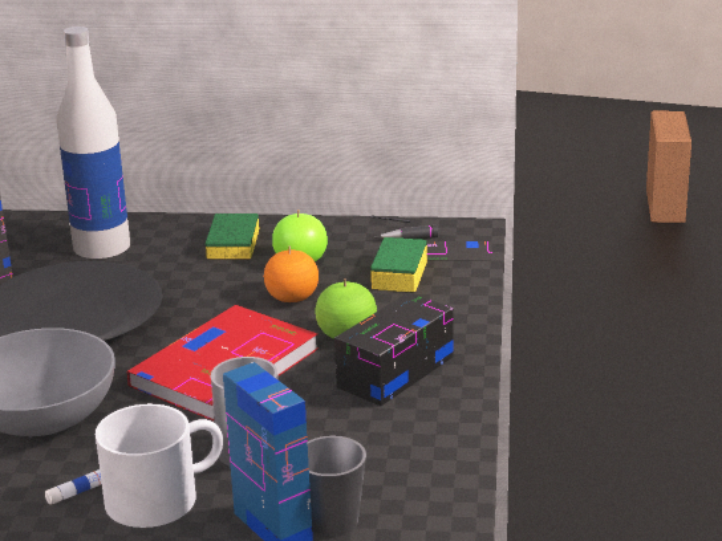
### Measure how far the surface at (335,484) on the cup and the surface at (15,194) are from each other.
114 centimeters.

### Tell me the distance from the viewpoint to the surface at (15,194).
240 centimeters.

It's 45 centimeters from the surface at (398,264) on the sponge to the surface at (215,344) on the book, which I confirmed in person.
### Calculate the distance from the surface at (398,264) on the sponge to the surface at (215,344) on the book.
45 centimeters.

